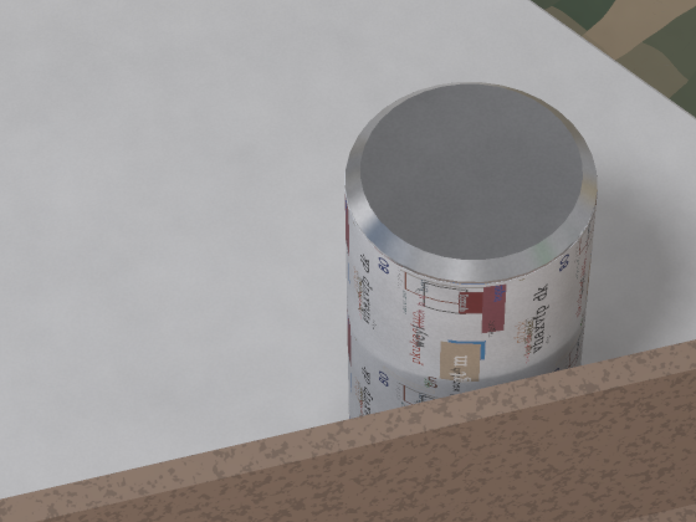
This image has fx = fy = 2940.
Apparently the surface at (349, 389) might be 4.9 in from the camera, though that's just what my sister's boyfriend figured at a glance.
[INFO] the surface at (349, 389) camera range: 33 in
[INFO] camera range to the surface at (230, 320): 34.9 in
